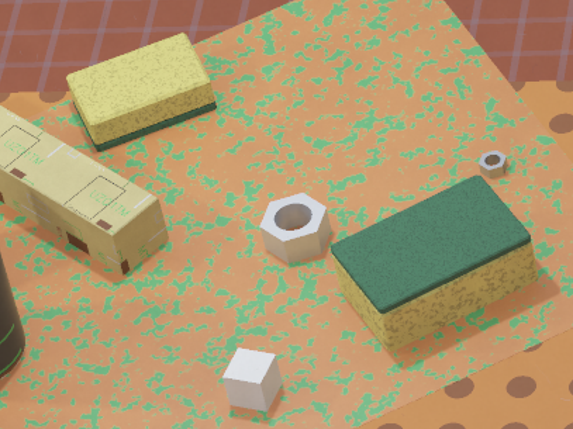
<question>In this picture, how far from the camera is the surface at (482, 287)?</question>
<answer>3.13 m</answer>
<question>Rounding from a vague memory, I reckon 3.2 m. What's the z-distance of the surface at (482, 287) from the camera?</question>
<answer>3.13 m</answer>
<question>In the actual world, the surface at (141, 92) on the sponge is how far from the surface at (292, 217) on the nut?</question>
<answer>0.15 m</answer>
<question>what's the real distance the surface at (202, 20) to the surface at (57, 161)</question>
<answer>1.32 m</answer>
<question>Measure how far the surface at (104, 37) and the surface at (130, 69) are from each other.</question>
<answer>1.25 m</answer>
